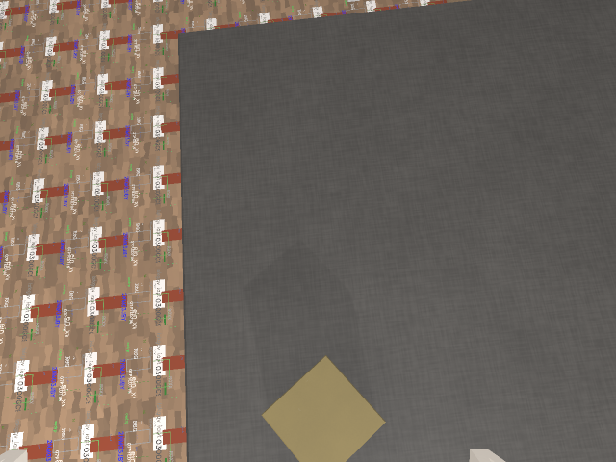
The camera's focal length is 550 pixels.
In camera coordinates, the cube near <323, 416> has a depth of 35.4 centimetres.
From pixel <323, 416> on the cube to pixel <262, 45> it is 35.6 centimetres.
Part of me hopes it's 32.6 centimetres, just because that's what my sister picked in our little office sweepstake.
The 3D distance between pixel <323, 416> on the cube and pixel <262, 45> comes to 35.6 centimetres.
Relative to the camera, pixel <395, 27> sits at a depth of 53.9 centimetres.
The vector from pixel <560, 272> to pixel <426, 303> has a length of 11.1 centimetres.
